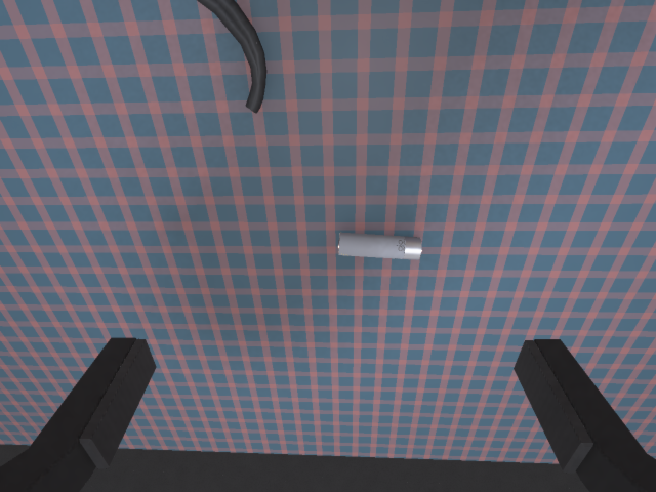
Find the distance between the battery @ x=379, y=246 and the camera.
roughly 229 mm
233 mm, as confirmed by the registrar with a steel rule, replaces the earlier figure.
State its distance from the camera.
233 mm
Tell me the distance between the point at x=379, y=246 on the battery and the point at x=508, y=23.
roughly 129 mm
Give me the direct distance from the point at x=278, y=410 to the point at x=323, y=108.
roughly 283 mm
